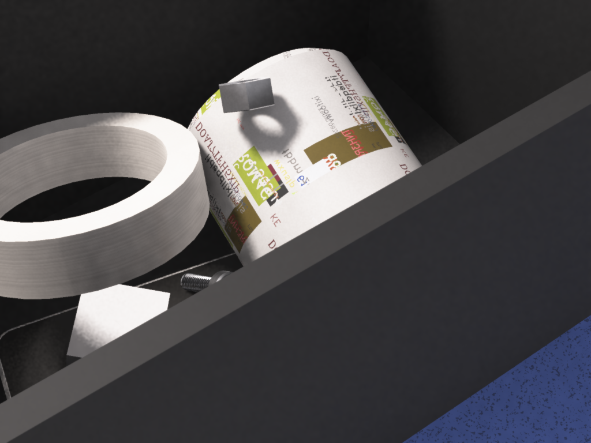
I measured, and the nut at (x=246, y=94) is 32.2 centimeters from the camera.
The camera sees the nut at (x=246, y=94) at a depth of 32.2 centimeters.
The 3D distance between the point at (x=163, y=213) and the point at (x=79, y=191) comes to 12.6 centimeters.
